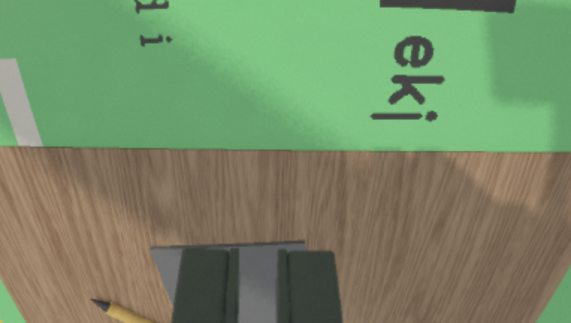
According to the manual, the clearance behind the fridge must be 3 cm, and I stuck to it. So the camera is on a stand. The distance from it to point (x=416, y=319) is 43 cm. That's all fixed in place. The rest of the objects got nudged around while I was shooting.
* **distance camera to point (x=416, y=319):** 43 cm
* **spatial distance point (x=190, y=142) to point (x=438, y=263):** 20 cm
